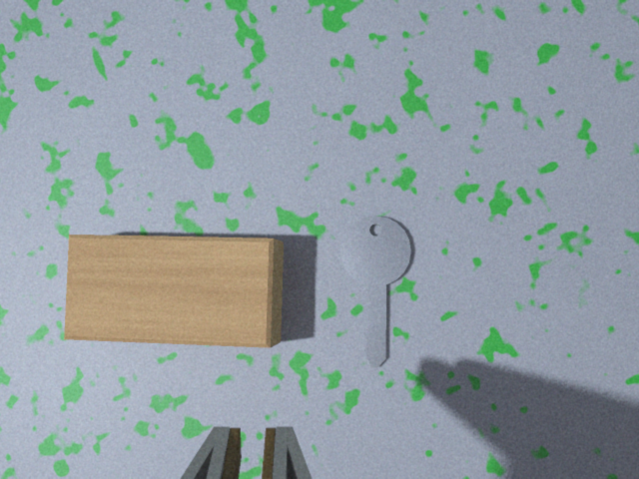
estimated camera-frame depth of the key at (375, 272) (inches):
9.3
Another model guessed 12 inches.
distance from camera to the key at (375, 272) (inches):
9.3
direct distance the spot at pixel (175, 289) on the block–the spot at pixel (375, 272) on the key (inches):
2.6
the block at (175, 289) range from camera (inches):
8.7
